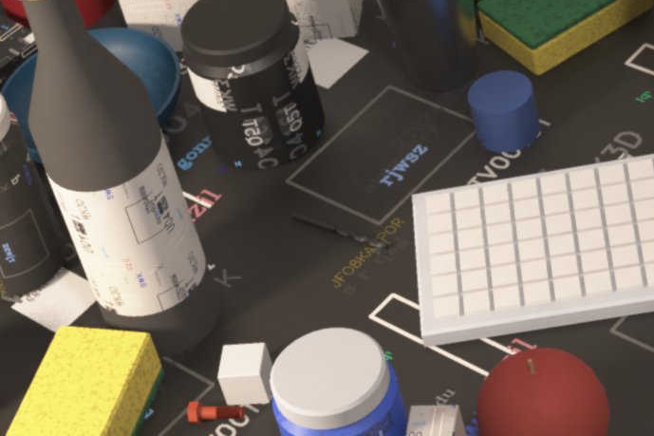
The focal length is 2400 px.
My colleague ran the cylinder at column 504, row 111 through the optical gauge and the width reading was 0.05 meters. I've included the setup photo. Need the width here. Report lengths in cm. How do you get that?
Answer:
Real size = 5.0 cm (as stated)
So the width is 5.0 cm.
